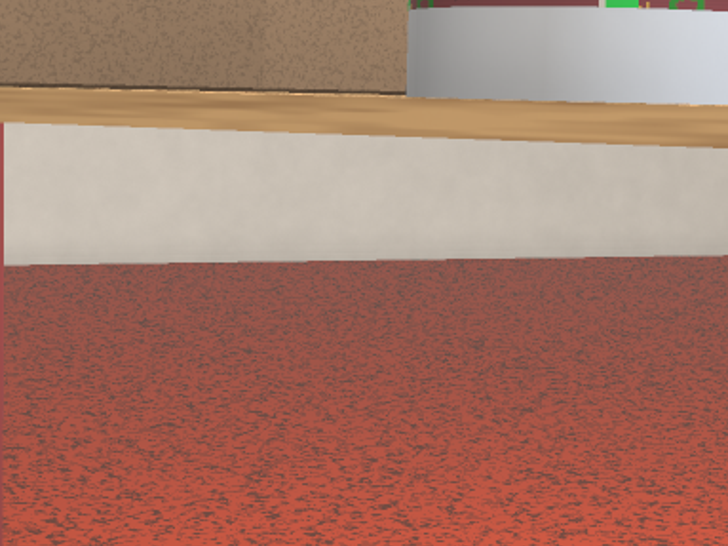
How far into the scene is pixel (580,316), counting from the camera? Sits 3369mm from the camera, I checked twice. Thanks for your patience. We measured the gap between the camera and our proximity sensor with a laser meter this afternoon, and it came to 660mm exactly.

3369mm

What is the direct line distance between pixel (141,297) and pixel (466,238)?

about 1172mm

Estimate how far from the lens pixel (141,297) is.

about 3481mm

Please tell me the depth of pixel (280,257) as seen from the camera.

about 4271mm

